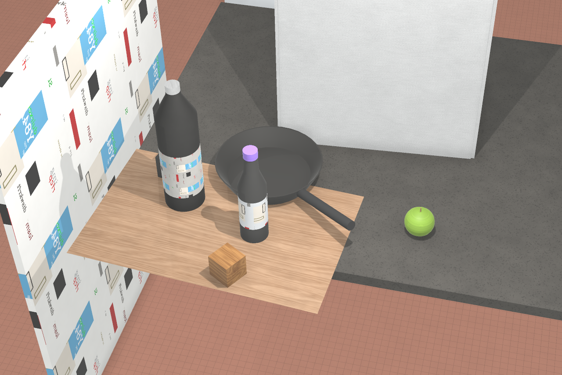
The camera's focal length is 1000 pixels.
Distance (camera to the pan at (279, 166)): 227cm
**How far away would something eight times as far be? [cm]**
1816

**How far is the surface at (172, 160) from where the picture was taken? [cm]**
208

